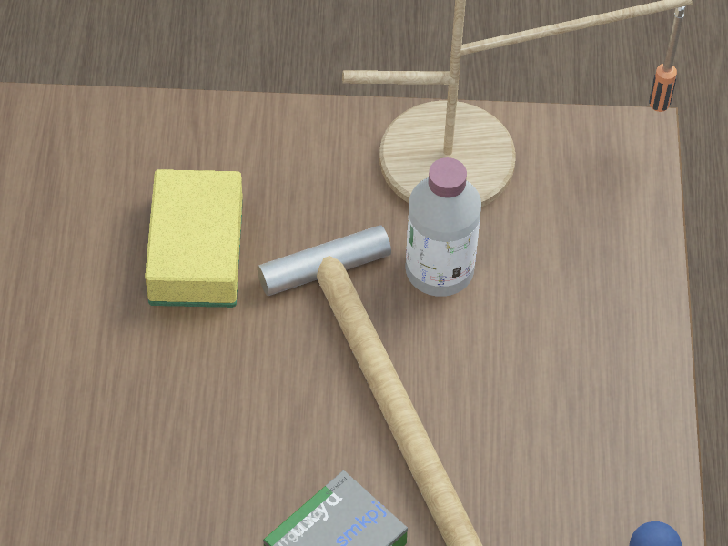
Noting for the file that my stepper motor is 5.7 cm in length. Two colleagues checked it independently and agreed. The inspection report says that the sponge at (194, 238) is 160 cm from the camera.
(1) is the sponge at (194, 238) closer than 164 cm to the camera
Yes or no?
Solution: Yes.
